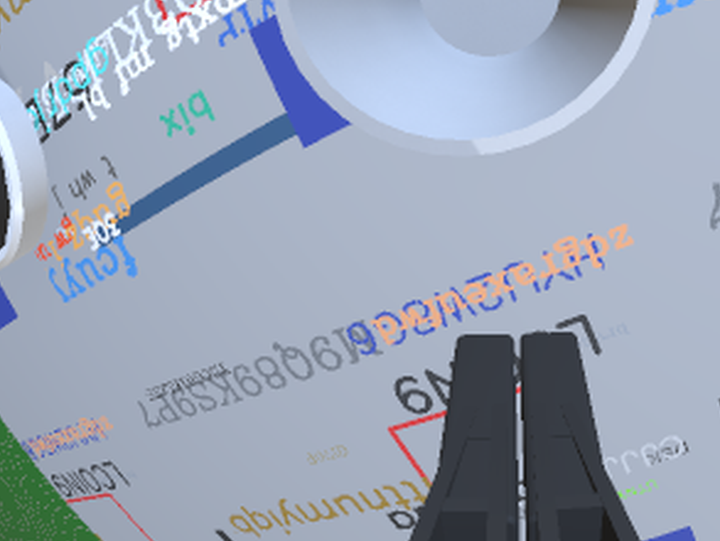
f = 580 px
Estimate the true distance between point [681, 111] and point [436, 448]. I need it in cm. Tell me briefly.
approx 16.4cm
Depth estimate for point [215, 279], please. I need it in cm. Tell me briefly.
The depth is 22.9cm.
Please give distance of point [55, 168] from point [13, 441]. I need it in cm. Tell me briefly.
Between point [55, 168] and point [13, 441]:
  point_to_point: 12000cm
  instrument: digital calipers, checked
It looks closer to 214.5cm, so I'd double-check that 12000cm.
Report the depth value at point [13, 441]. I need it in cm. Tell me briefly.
Estimated at 187.8cm.
